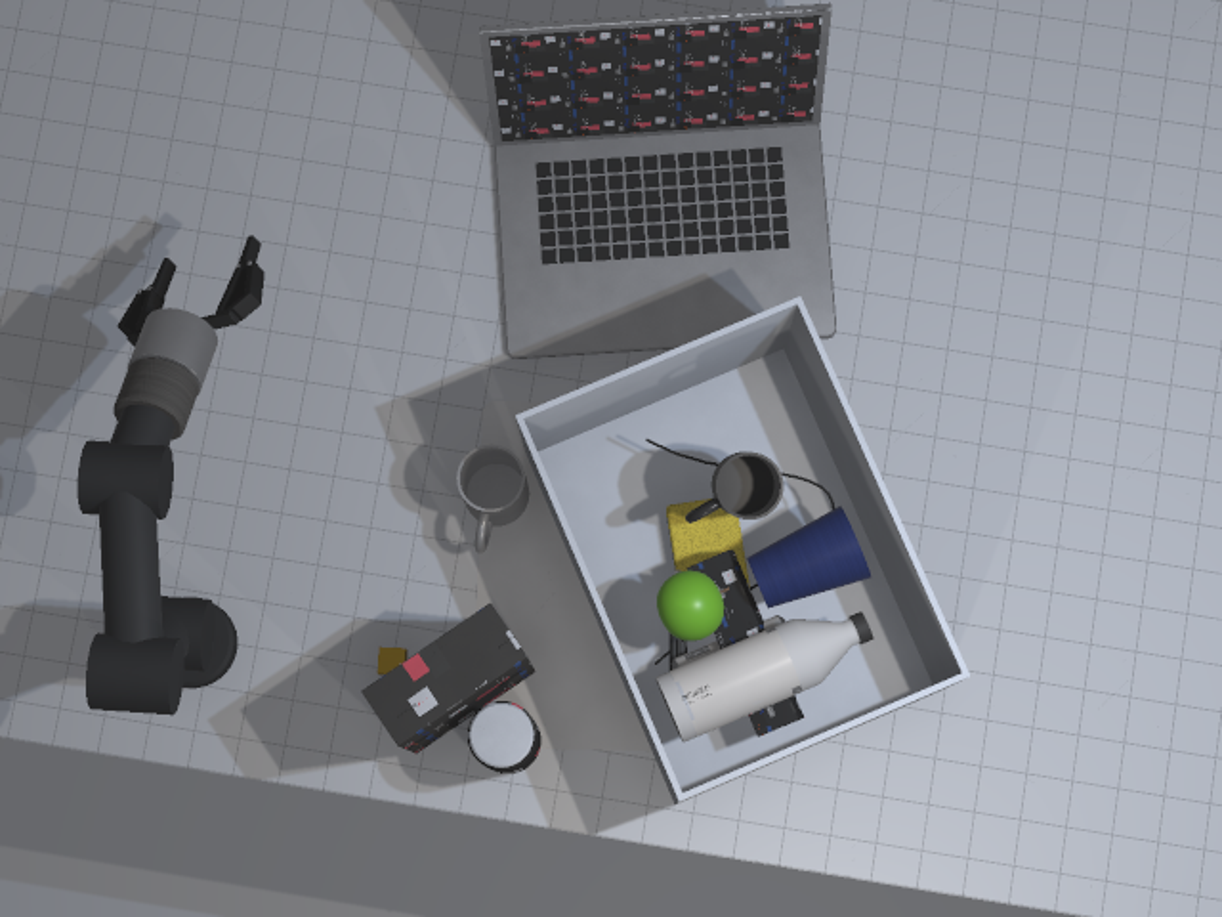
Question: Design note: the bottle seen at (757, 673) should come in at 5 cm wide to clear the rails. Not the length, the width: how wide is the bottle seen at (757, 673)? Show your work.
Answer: Distance from the camera: about 237.7 cm
Opposite edges: (754, 634), (782, 699)
Span in pixels = sqrt((782 - 754)^2 + (699 - 634)^2) = 71 px
Focal length: about 2440 px
Physical span = distance from the camera * span in pixels / focal length = 237.7 * 71 / 2440 = 6.9 cm
